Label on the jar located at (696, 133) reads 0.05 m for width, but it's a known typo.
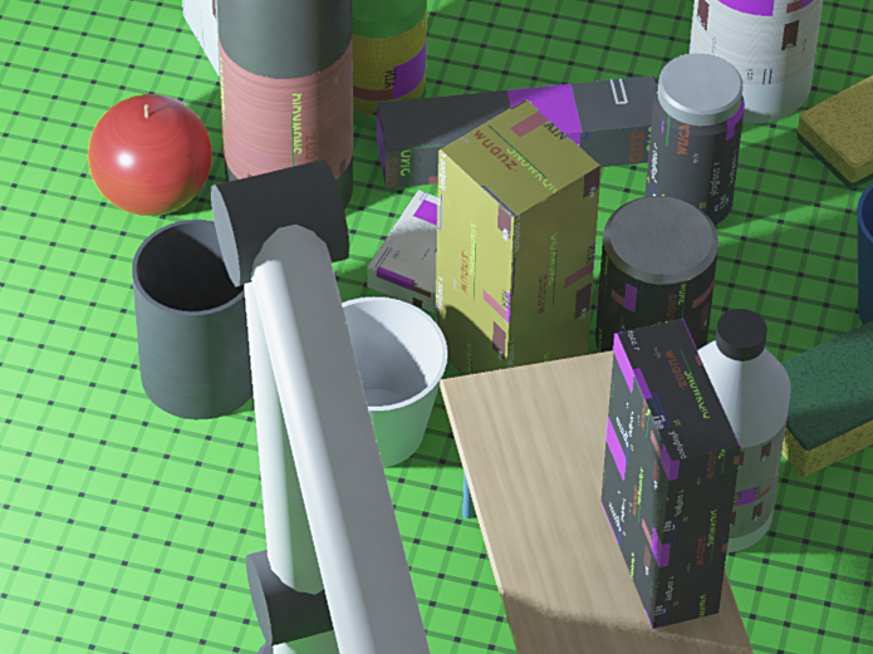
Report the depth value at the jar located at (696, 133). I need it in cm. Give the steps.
Physical span ≈ 5.9 cm
Opposite edges: (651, 131), (739, 142)
Apparent span = √((739 − 651)² + (142 − 131)²) = 89 px
Focal length ≈ 3370 px
Depth = focal length × physical span / apparent span = 3370 × 5.9 / 89 = 223.4 cm
